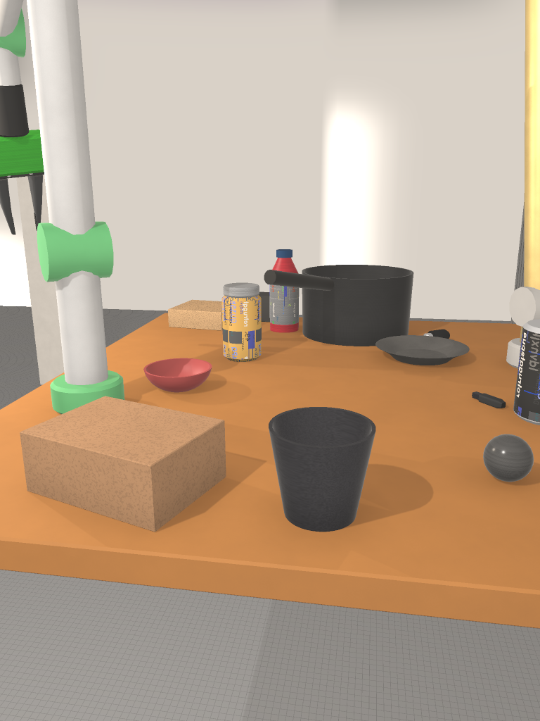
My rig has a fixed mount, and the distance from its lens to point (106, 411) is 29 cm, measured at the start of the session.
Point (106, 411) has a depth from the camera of 29 cm.
